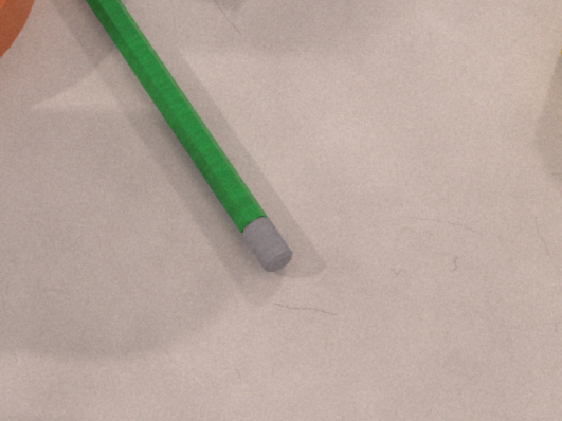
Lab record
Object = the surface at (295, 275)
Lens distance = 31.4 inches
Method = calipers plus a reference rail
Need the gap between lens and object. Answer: 31.4 inches
